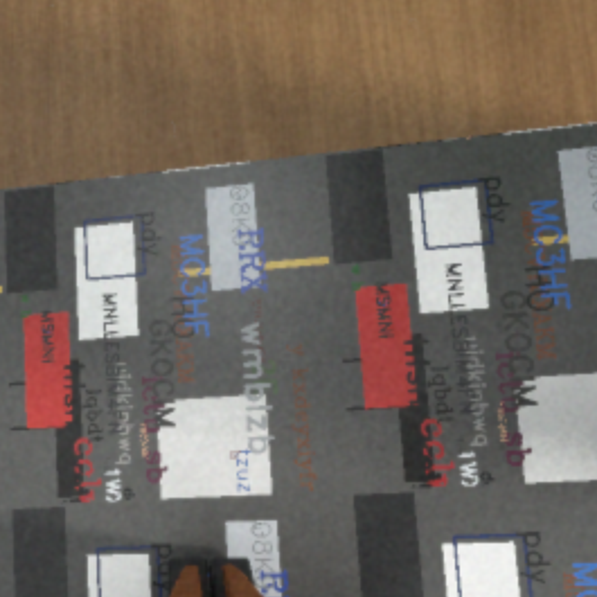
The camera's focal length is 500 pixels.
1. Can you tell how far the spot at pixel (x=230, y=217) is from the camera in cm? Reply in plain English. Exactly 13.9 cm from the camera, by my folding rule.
Relative to the camera, the spot at pixel (x=230, y=217) sits at a depth of 13.9 cm.
